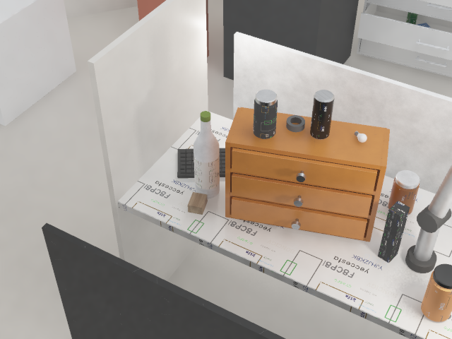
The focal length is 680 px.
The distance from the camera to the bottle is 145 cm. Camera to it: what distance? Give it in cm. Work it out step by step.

Depth = 145.0 cm, as given
So the depth is 145.0 cm.
